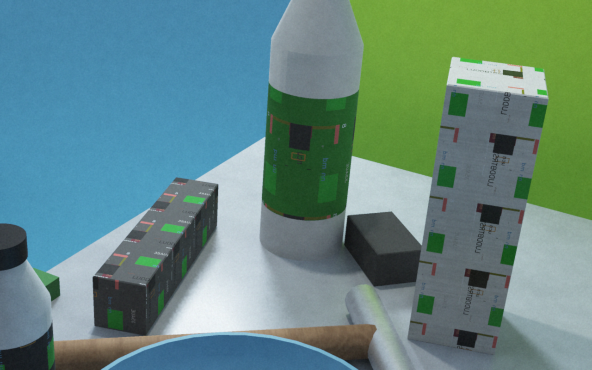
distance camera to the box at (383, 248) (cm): 70.2
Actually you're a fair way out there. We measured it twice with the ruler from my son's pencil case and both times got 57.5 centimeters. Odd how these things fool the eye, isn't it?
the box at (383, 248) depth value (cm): 57.5
